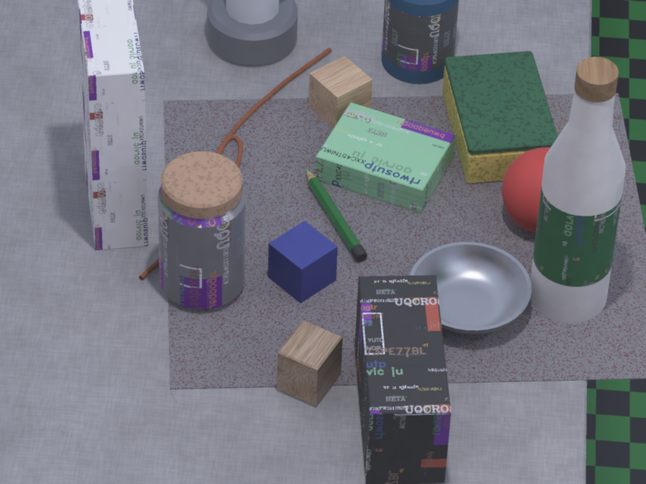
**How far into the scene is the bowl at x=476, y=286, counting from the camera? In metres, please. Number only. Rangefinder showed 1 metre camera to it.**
1

